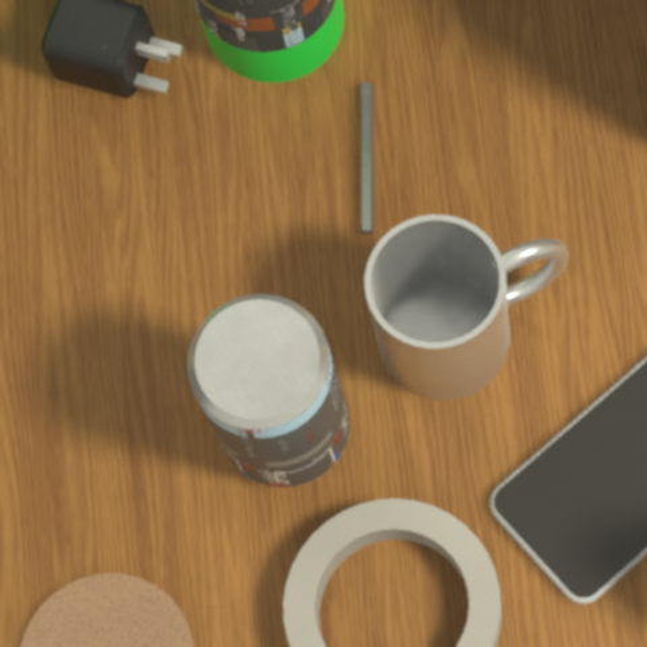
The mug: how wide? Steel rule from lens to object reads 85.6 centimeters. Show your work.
Depth: about 85.6 cm, as given
Endpoints: (375, 246), (508, 331)
Apparent span = sqrt((508 - 375)^2 + (331 - 246)^2) = 158 px
Focal length: about 2310 px
True span = depth * apparent span / focal length = 85.6 * 158 / 2310 = 5.9 cm
